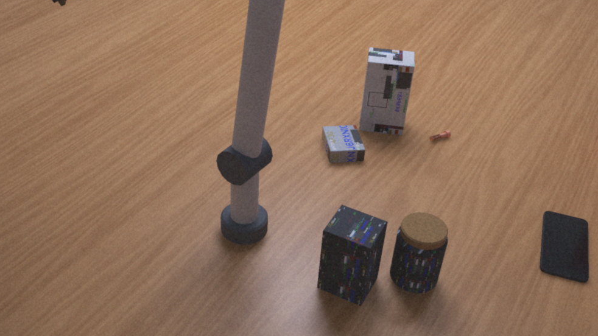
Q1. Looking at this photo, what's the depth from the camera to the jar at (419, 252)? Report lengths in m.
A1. approximately 1.032m

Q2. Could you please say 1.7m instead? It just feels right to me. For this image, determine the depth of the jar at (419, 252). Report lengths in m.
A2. approximately 1.032m

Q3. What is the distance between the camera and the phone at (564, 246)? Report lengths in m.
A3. approximately 1.182m

